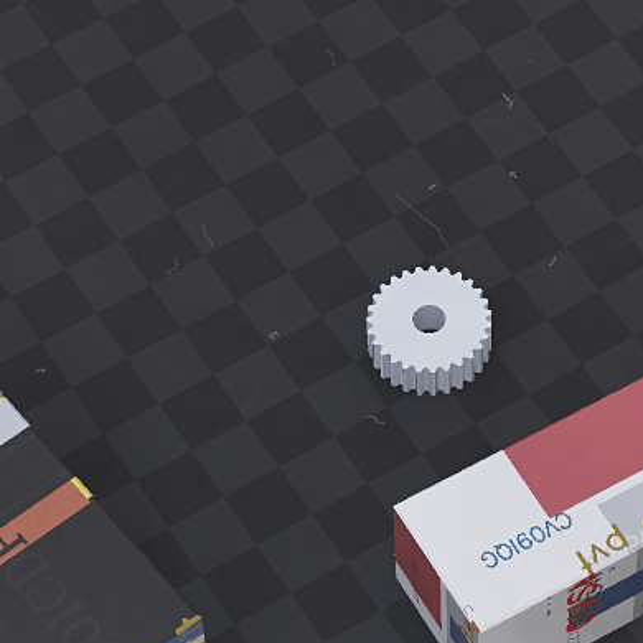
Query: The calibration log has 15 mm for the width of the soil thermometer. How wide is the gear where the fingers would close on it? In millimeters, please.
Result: 34
